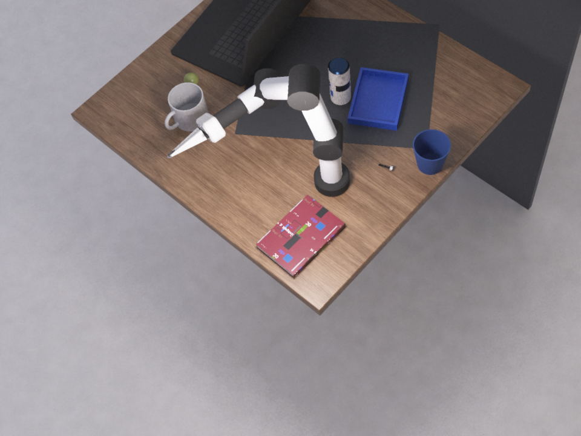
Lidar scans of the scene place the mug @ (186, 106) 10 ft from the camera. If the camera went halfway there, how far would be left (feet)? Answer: 5
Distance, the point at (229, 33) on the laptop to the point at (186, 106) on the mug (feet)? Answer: 1
